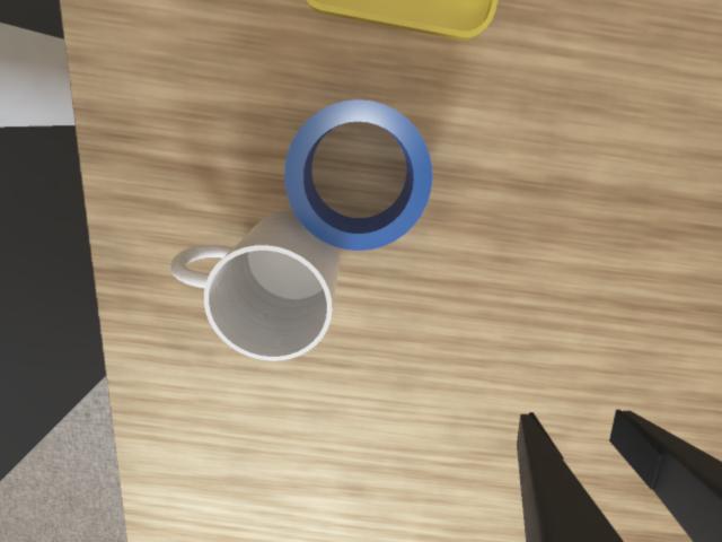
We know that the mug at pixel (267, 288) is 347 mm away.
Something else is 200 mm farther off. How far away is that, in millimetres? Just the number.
547
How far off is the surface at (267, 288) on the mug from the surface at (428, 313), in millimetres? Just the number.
147
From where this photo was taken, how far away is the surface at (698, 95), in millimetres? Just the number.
292
